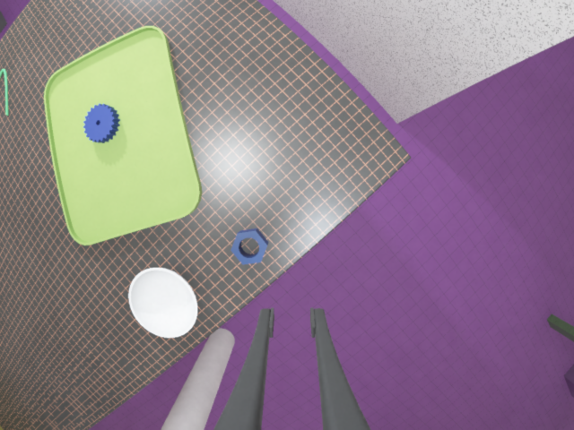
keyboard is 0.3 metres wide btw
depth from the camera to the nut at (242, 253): 0.38 metres
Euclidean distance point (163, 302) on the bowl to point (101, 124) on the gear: 0.25 metres
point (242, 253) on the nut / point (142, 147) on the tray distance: 0.19 metres
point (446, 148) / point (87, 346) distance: 1.11 metres
